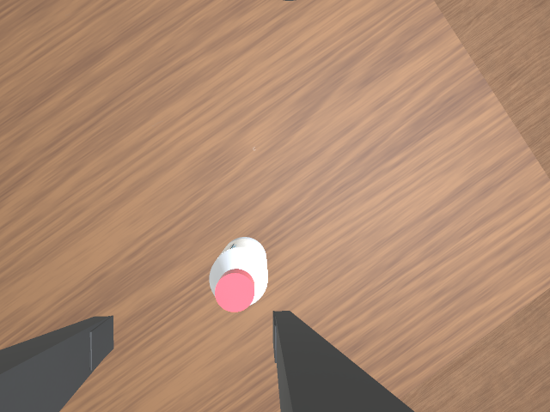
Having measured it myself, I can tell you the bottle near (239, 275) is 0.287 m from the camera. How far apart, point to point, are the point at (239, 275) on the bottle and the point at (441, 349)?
0.408 m
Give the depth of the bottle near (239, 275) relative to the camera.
From what you told me, 0.287 m.
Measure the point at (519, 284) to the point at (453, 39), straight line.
I get 0.431 m.
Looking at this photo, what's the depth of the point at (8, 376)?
0.106 m.
